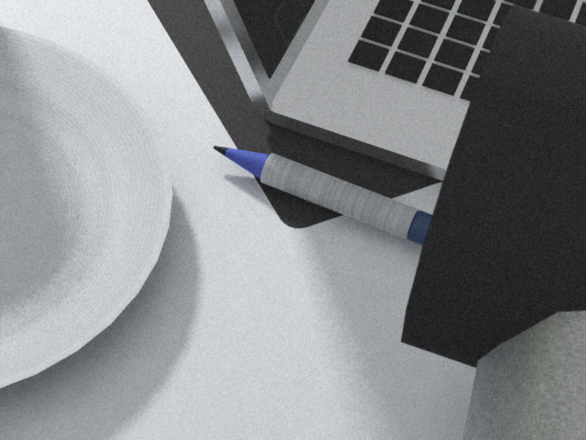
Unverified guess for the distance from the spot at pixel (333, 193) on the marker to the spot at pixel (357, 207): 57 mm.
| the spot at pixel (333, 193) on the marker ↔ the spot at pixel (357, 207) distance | 12 mm |
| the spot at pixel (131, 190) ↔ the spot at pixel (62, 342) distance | 87 mm |
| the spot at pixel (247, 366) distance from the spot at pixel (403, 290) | 80 mm |
